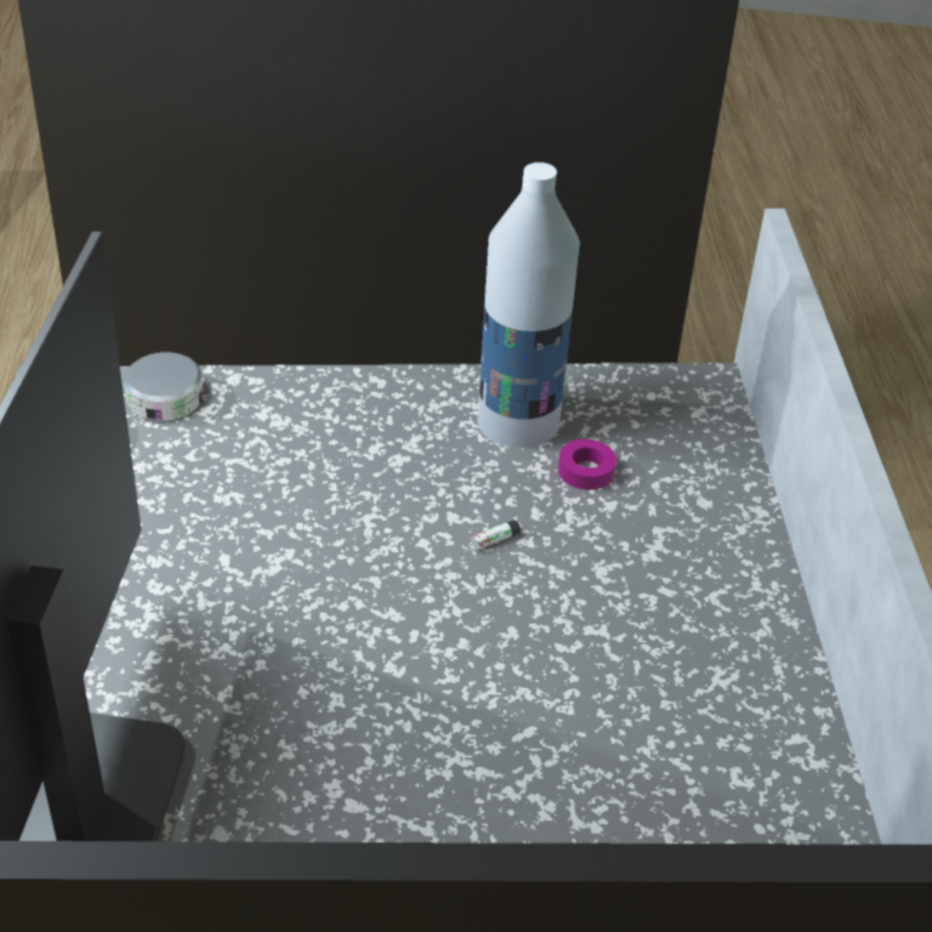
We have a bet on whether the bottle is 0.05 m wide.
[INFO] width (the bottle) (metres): 0.09
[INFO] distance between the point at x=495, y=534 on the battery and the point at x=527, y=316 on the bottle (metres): 0.22
